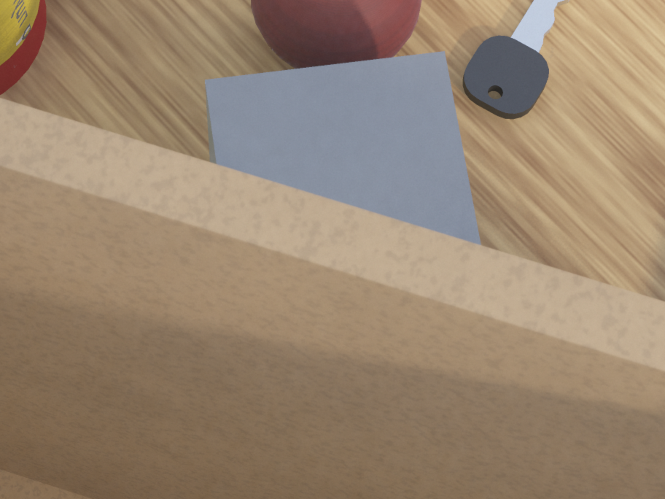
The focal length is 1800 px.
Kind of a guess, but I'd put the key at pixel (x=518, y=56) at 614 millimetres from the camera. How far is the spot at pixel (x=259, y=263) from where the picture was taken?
233 millimetres.
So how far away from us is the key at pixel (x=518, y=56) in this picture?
477 millimetres.
